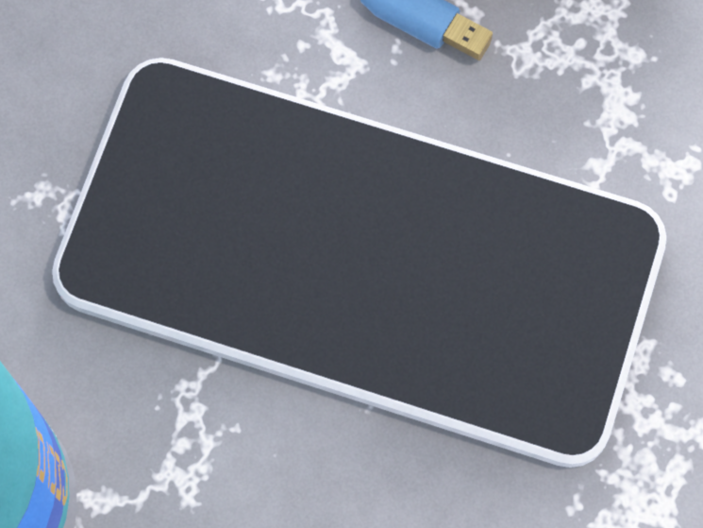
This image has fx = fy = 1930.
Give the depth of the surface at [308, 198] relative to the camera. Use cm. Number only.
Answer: 53.7
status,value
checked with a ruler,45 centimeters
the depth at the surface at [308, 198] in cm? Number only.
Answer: 45
